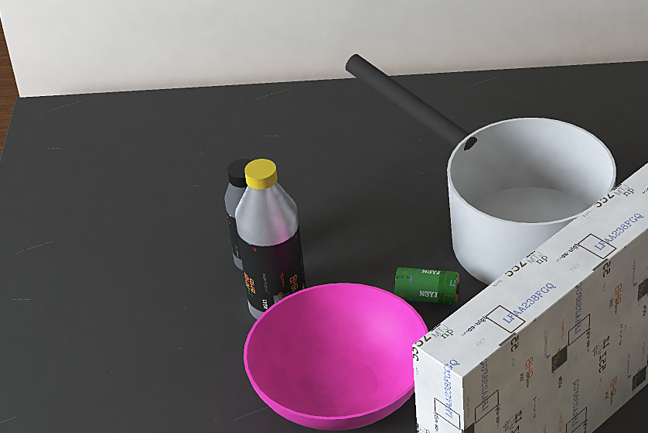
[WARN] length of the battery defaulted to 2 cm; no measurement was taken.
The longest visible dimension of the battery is 6 cm.
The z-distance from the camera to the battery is 160 cm.
